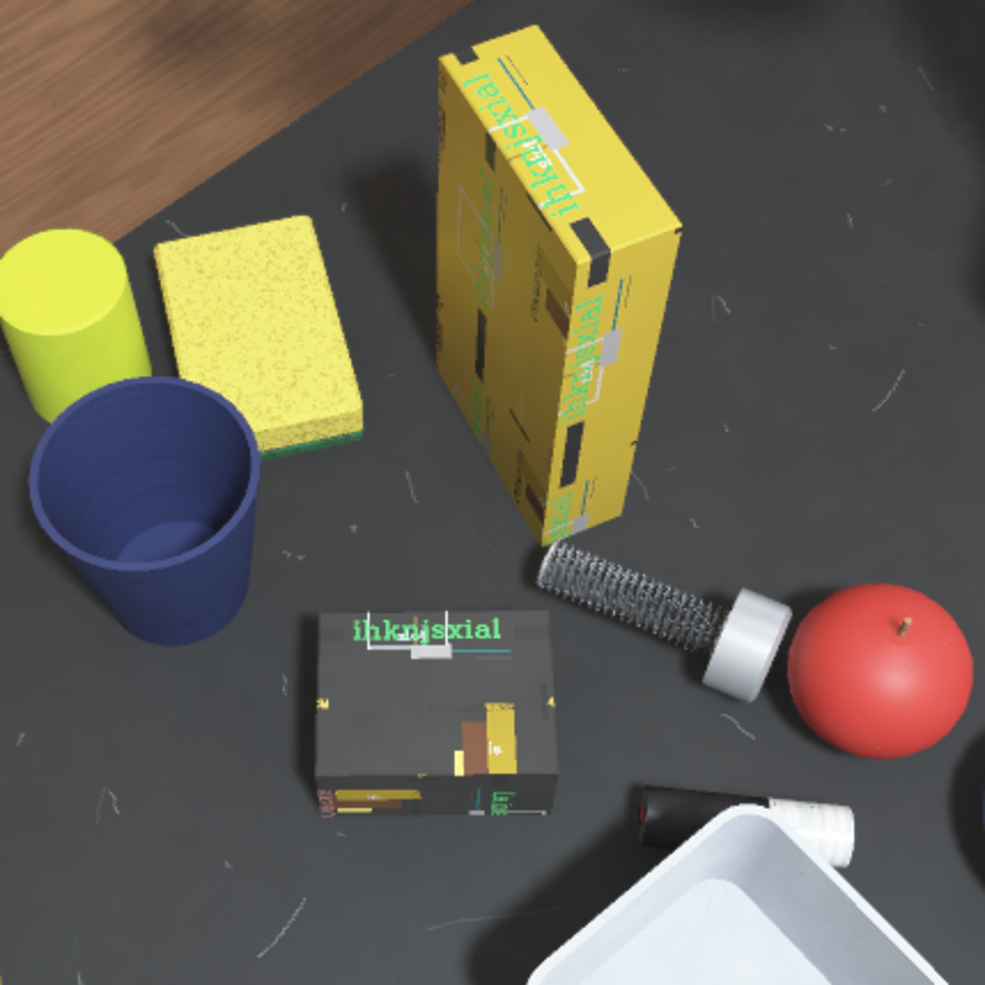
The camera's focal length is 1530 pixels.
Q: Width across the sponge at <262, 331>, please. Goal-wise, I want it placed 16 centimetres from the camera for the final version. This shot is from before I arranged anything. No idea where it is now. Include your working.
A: Depth ≈ 62.5 cm
Edges: (178, 358), (338, 325)
Size in pixels = √((338 - 178)² + (358 - 325)²) = 163 px
Actual size = depth × size in pixels / focal length = 62.5 × 163 / 1530 = 6.7 cm
